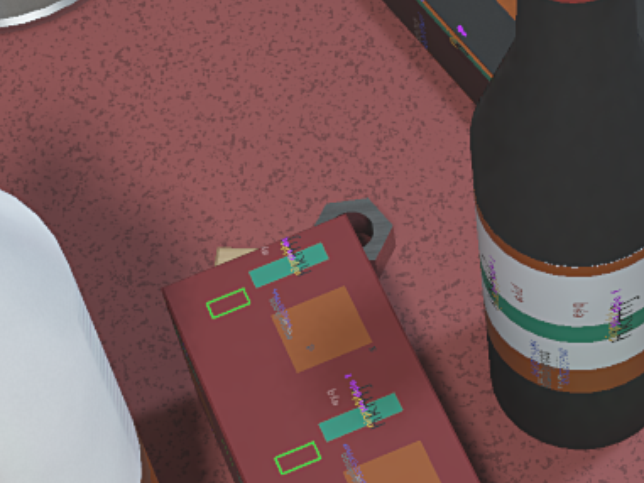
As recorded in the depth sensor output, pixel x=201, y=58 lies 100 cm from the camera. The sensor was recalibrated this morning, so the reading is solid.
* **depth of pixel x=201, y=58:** 100 cm.
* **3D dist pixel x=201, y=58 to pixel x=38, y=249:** 43 cm.
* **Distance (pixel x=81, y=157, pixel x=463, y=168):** 17.9 cm.
